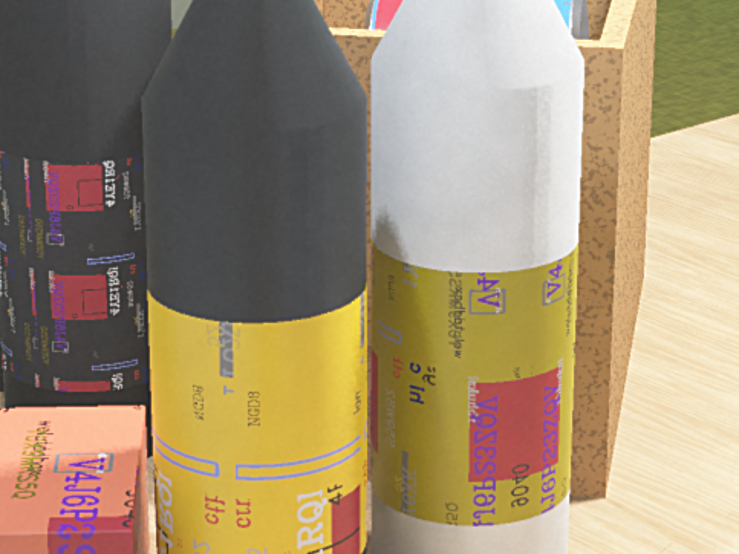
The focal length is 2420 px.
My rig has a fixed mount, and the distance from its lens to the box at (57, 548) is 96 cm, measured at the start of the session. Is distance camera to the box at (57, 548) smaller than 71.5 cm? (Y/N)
N
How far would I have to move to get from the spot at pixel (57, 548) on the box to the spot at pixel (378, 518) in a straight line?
16.1 cm
